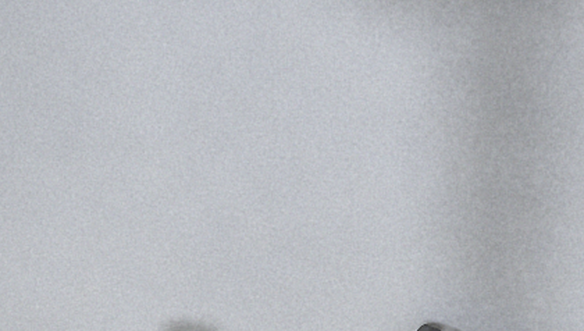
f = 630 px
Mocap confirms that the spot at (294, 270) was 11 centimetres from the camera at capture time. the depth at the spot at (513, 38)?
8.4 centimetres
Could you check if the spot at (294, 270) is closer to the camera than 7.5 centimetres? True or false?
false
